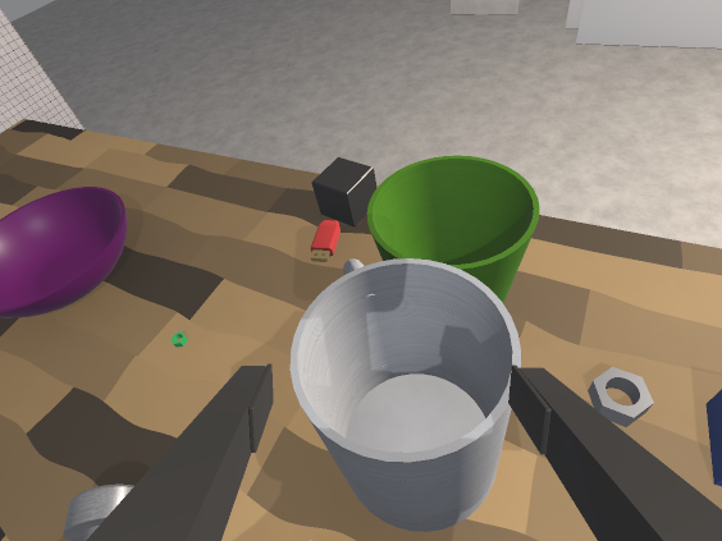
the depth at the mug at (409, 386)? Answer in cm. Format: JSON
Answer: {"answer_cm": 27.4}
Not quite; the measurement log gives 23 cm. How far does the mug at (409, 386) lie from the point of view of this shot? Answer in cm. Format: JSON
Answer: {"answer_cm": 23}
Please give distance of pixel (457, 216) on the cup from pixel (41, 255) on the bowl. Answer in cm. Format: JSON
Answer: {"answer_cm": 32.2}
